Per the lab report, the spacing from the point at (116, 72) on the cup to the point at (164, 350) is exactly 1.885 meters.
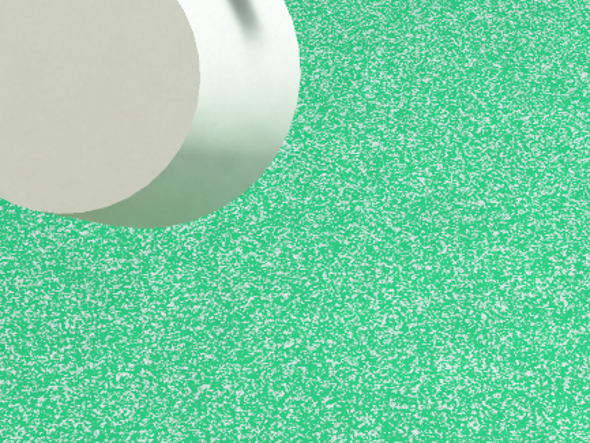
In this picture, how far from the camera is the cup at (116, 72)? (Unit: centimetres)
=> 49.3 centimeters
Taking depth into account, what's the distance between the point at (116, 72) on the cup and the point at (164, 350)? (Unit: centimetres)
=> 188.5 centimeters
